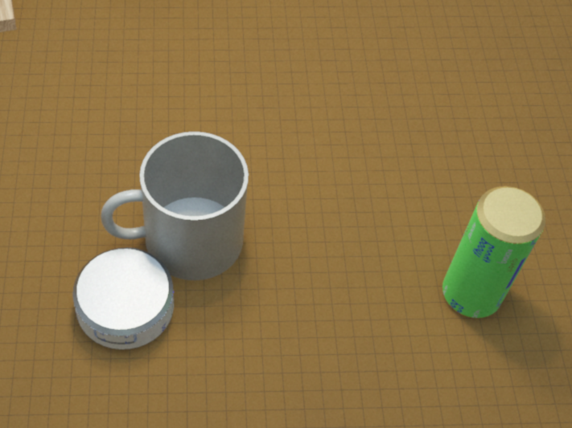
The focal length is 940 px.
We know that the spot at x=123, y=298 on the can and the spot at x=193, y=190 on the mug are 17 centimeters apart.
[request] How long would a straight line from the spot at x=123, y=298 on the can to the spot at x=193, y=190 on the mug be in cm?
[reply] 17
